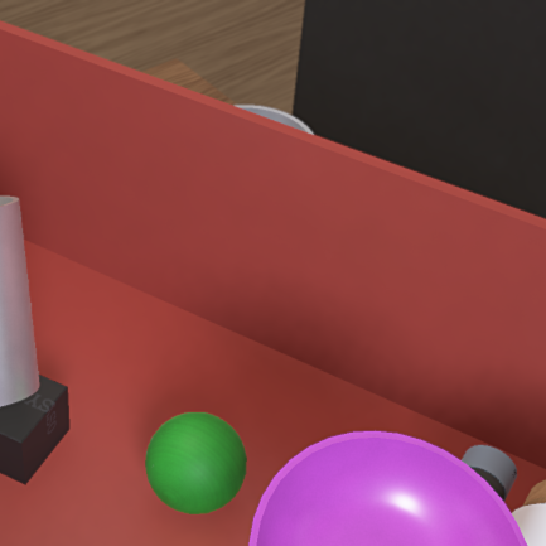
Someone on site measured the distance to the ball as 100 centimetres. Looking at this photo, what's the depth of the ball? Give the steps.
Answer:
Depth ≈ 100.0 cm (from the question)
Answer: 100.0 cm
